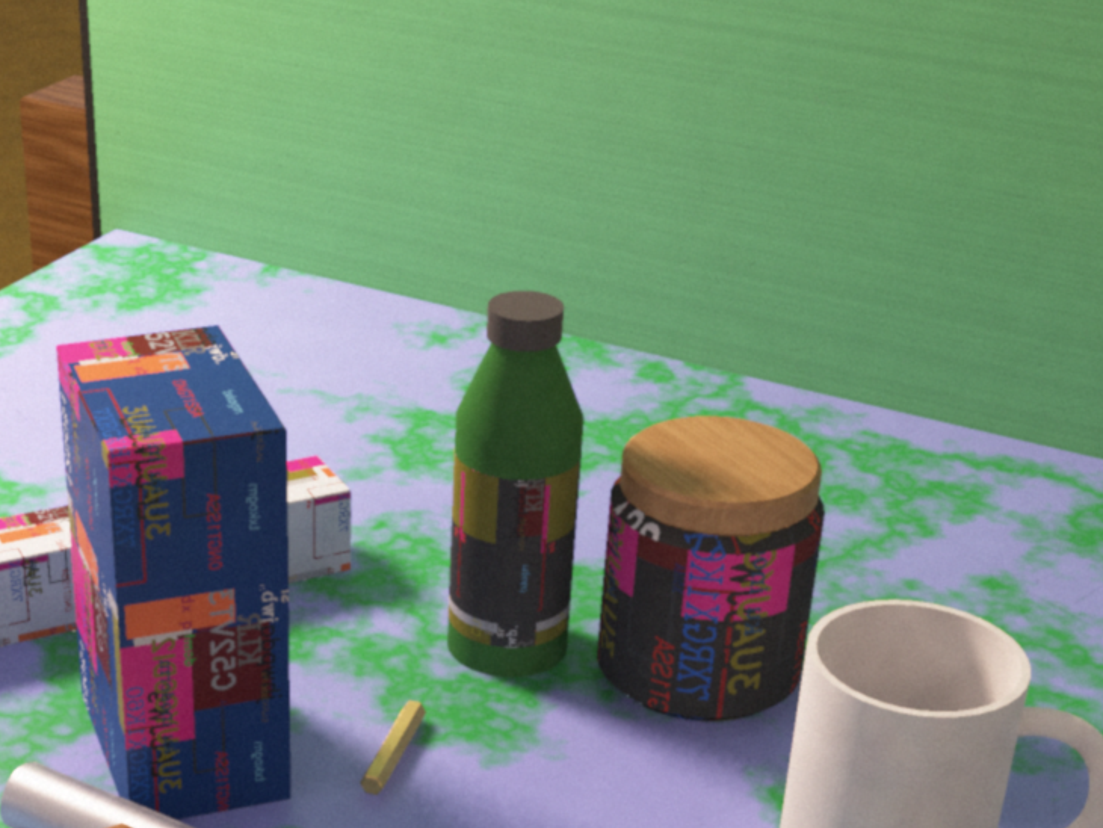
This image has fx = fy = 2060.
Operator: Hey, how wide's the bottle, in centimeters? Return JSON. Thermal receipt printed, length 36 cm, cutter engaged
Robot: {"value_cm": 5}
